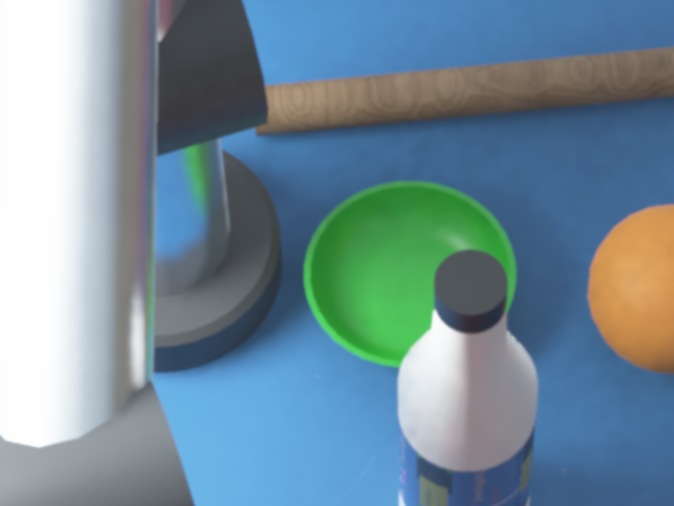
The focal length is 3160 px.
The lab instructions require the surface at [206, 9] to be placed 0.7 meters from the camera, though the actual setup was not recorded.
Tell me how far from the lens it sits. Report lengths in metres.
around 1.3 meters
